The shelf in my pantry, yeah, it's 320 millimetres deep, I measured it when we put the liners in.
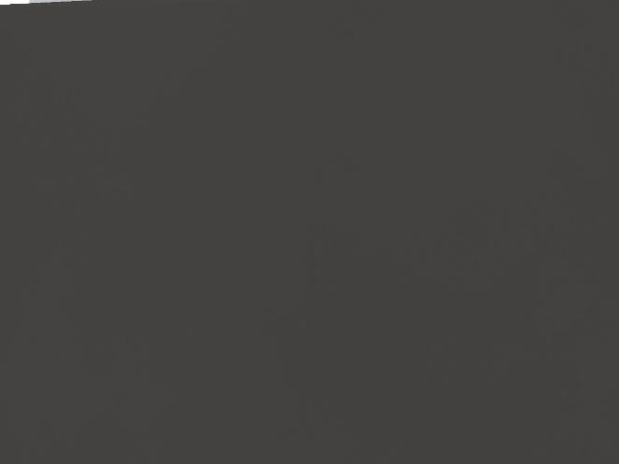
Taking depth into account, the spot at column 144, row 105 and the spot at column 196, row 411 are 52 millimetres apart.
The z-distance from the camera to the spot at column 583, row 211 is 516 millimetres.
